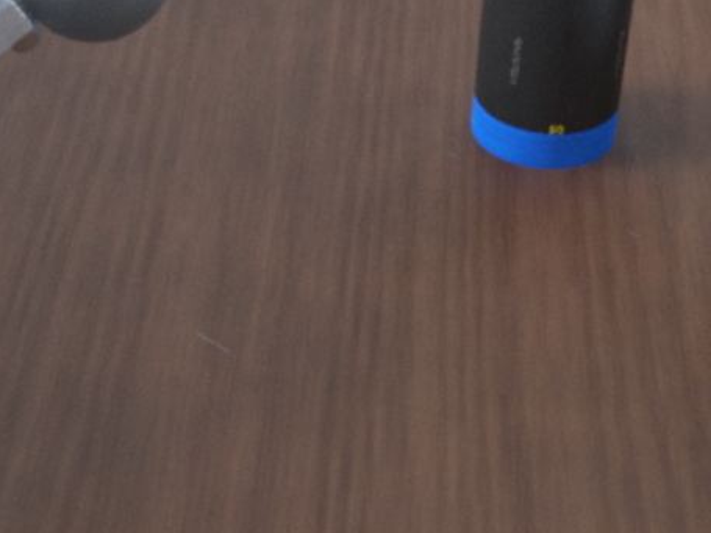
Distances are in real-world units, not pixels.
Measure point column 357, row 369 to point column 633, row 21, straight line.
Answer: 25 centimetres
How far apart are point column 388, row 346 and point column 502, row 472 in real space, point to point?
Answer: 6.4 centimetres
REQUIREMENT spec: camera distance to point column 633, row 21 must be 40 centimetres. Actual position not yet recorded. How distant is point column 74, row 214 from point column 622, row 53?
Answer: 20.2 centimetres
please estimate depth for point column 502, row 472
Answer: 54.2 centimetres
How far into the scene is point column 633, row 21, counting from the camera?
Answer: 75.4 centimetres
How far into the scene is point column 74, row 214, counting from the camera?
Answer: 63.4 centimetres
